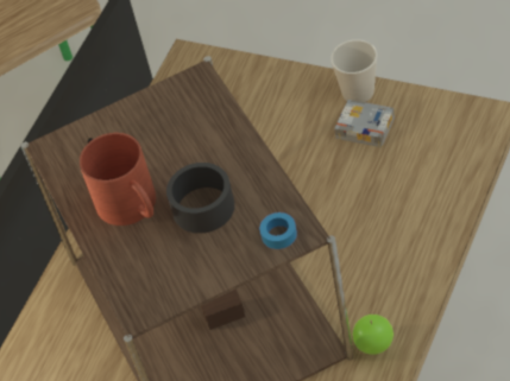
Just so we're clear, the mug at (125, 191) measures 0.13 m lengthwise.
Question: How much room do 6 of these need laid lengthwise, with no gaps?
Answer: 0.78 m

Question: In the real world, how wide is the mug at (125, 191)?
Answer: approximately 0.08 m

